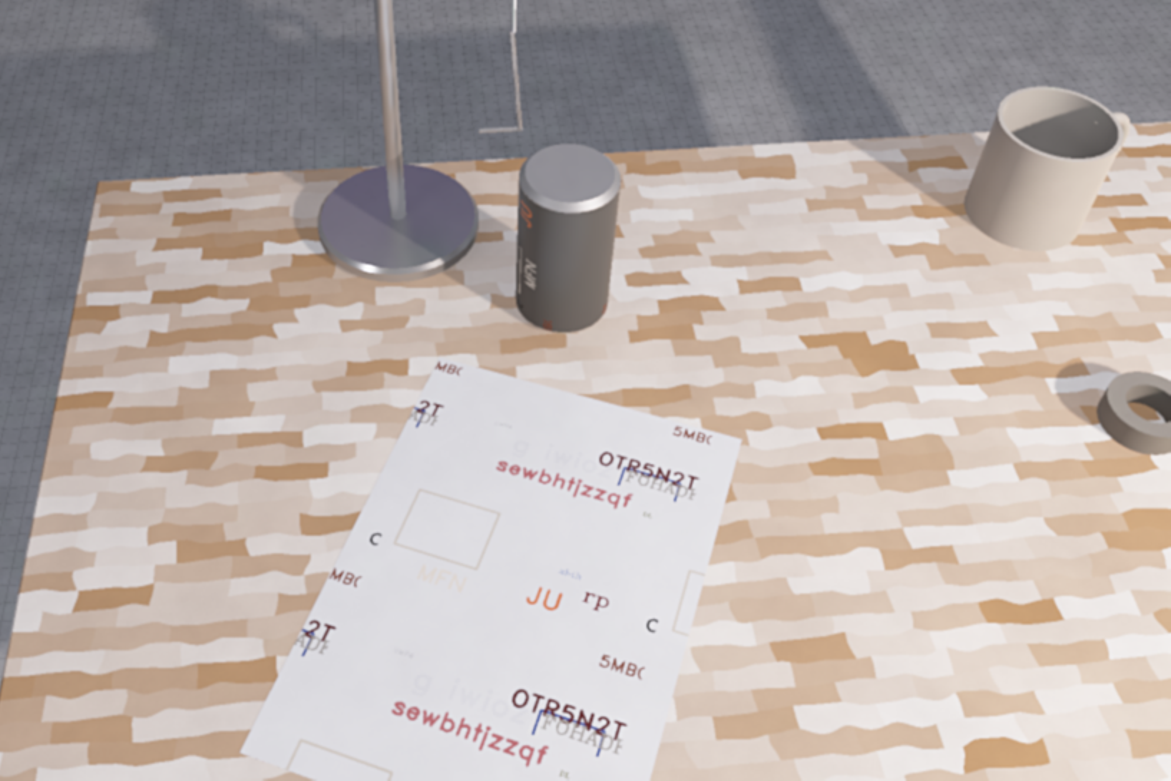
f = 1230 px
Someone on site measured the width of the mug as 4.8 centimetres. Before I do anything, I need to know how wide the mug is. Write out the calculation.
True span ~ 4.8 cm (your figure)
There's nothing to calculate: the width is 4.8 cm.
